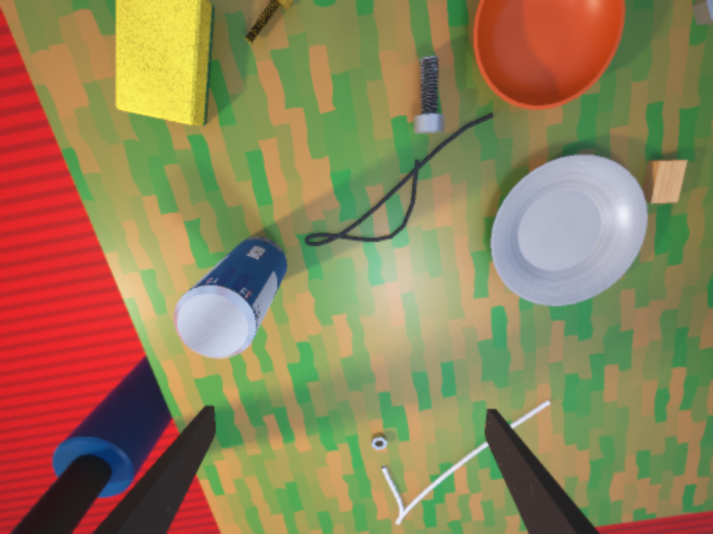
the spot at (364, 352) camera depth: 15.8 in
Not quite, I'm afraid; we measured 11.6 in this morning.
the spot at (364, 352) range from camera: 11.6 in
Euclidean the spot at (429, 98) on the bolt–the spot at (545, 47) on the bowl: 3 in
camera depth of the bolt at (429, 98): 8.8 in
